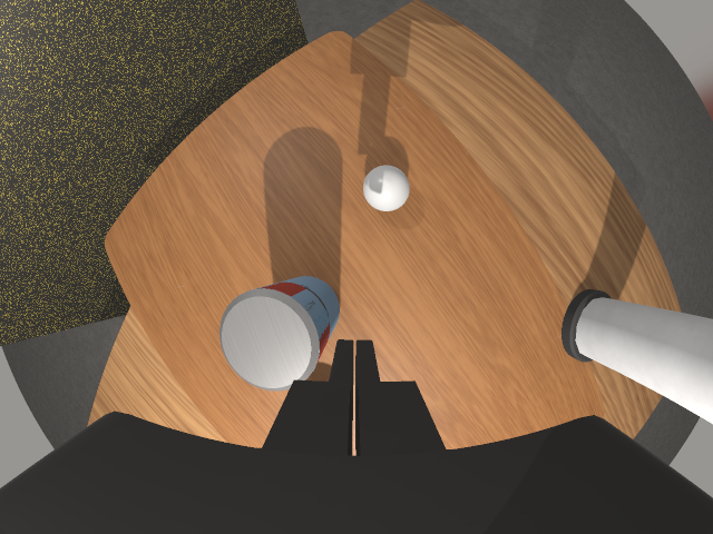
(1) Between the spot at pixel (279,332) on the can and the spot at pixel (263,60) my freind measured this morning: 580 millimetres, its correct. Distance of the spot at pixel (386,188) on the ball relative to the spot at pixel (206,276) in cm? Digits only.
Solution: 17.9
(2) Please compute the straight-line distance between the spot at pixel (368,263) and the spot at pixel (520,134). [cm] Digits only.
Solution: 19.7
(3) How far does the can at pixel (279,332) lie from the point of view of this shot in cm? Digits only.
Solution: 12.8
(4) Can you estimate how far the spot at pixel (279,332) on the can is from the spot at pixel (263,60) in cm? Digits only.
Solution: 58
